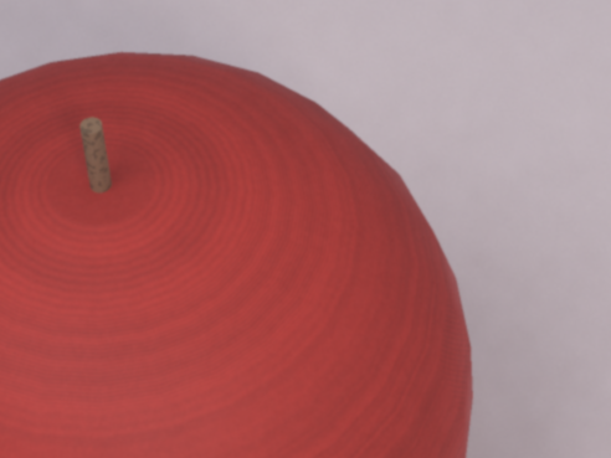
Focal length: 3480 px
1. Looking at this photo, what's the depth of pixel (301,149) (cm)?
40.9 cm.
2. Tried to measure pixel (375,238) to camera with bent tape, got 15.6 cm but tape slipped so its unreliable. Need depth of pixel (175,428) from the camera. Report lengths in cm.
38.8 cm.
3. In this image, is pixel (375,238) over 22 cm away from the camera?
Yep.
